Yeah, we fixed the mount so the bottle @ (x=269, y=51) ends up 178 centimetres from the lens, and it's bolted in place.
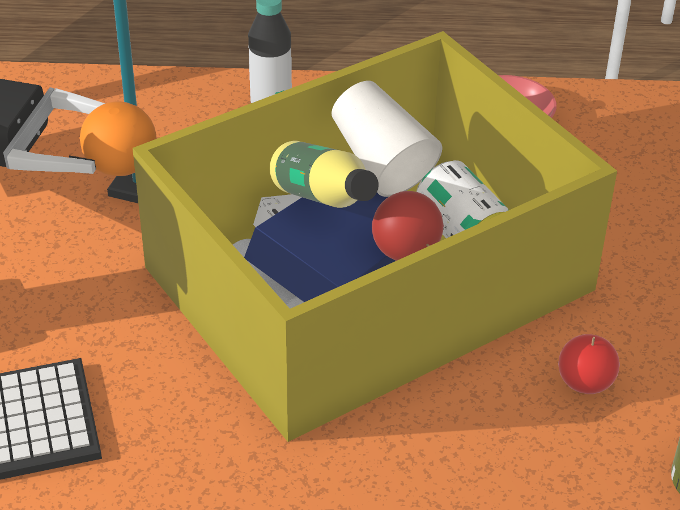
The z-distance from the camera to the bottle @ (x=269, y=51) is 178 centimetres.
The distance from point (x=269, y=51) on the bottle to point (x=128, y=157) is 31 centimetres.
